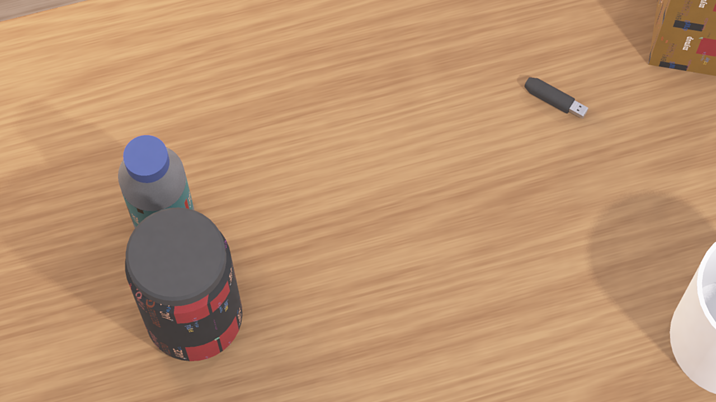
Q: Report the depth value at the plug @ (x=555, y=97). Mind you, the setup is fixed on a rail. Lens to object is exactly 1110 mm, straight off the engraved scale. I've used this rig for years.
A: 1110 mm
